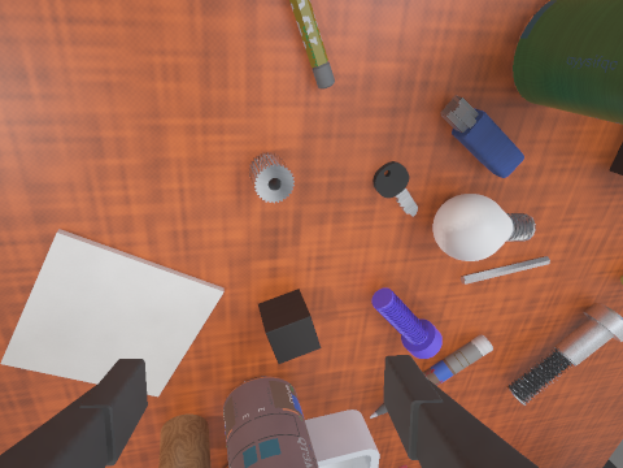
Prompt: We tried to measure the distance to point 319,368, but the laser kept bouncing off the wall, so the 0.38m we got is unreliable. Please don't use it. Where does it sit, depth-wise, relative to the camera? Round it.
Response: ~0.28m

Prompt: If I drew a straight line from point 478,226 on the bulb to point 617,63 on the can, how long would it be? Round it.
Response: ~0.09m

